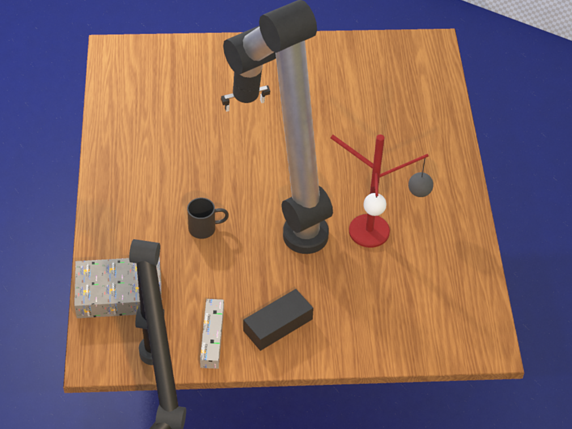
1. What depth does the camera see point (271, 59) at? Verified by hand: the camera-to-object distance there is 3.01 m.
3.01 m.
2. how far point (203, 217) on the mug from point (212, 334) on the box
0.33 m.
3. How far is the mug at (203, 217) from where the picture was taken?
3.17 m.
